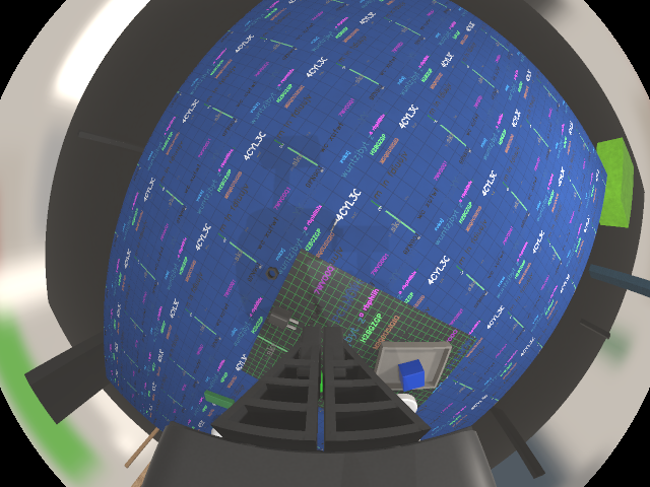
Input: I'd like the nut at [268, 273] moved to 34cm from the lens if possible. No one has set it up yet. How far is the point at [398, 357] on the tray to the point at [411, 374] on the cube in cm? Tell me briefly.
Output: About 4.6 centimeters.
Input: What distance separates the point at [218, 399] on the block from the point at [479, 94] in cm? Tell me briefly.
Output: About 89.1 centimeters apart.
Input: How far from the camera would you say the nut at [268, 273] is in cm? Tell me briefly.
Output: 36 centimeters or so.
